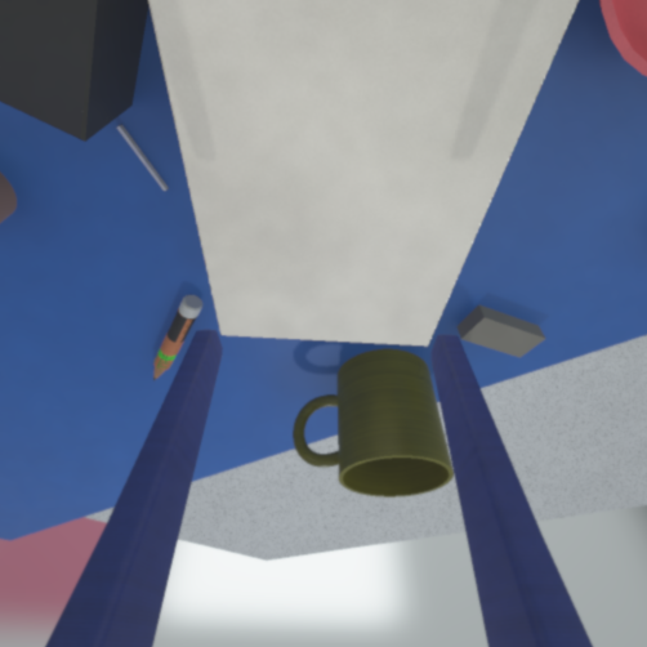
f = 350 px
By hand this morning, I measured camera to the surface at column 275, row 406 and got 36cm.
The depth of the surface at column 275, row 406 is 36cm.
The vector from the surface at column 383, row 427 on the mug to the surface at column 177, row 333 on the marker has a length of 16cm.
